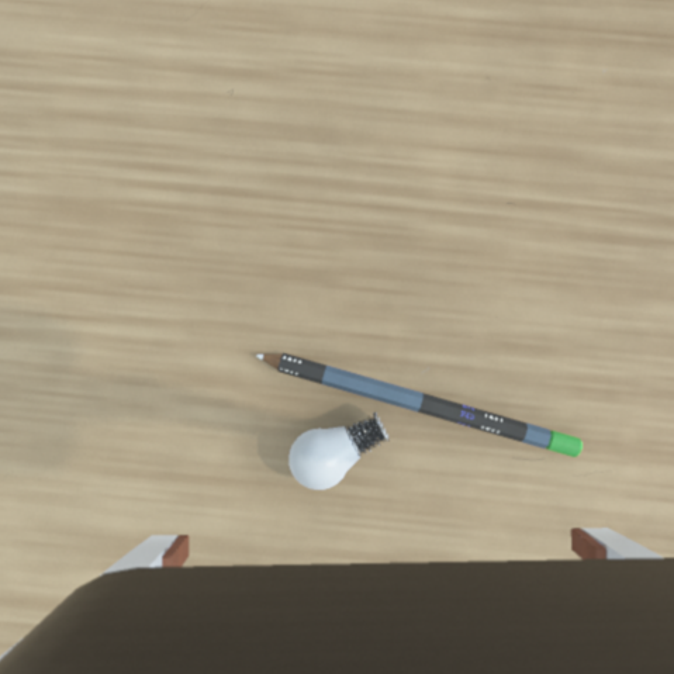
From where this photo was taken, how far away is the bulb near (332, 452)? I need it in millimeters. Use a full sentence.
The bulb near (332, 452) has a depth from the camera of 209 mm.

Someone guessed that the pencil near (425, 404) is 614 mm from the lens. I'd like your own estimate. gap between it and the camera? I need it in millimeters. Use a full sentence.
The pencil near (425, 404) has a depth from the camera of 220 mm.

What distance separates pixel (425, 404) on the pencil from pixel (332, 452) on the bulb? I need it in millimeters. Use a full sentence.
Measured point to point, pixel (425, 404) on the pencil and pixel (332, 452) on the bulb are 38 mm apart.

